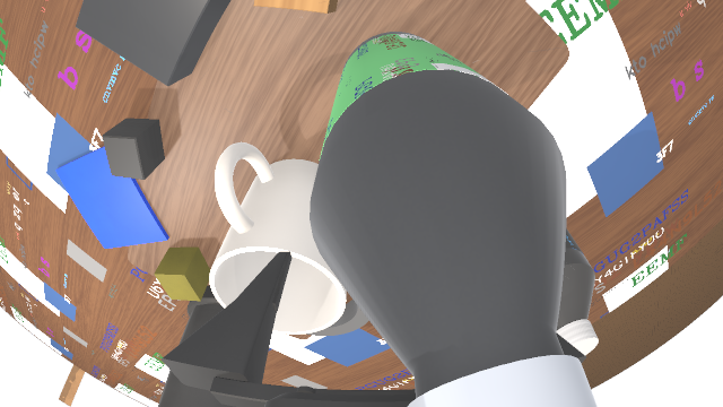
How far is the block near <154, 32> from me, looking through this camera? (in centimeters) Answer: 13.5 centimeters
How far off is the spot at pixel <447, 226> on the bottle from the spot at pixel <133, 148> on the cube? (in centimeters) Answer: 21.4 centimeters
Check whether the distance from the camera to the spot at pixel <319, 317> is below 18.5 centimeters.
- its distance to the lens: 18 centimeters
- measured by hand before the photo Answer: yes
